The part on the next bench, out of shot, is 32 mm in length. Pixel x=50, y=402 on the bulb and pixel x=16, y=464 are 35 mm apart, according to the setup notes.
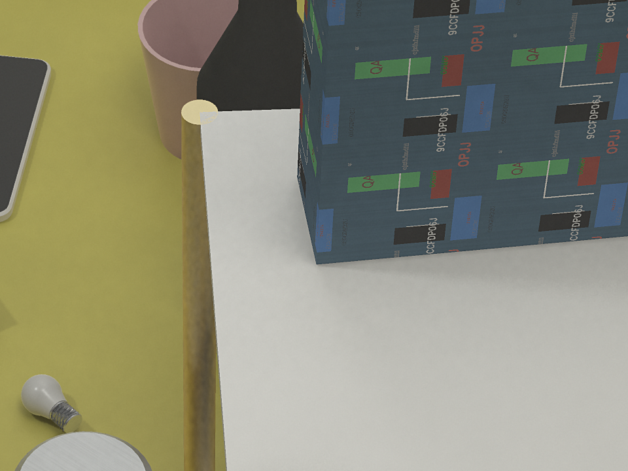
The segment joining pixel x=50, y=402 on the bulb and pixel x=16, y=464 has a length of 35 mm.
